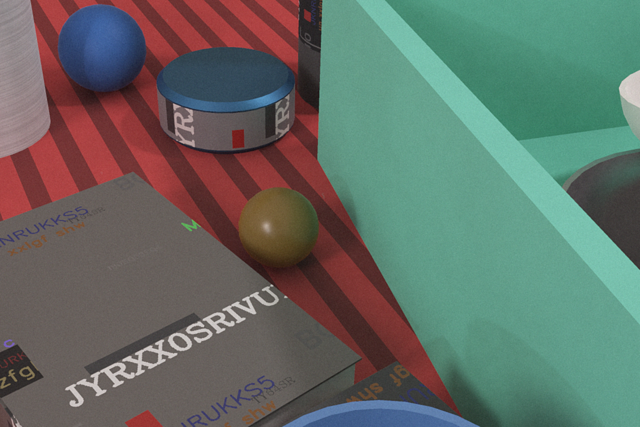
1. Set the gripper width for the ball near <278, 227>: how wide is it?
approximately 3.8 cm
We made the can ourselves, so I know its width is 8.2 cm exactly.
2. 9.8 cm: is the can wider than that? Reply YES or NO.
NO
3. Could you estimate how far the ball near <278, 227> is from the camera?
approximately 41.5 cm
